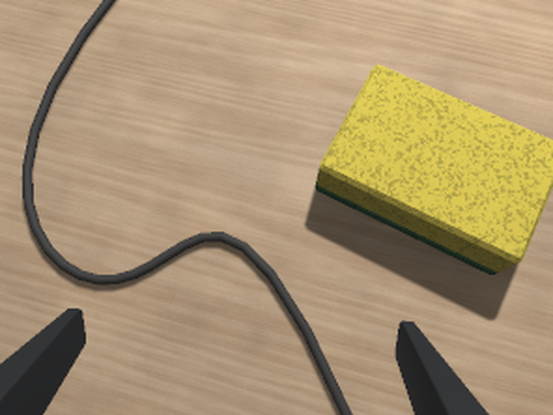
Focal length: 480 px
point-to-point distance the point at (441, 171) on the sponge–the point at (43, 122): 20 cm
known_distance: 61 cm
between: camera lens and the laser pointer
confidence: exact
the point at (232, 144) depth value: 25 cm
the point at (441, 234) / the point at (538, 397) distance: 8.3 cm
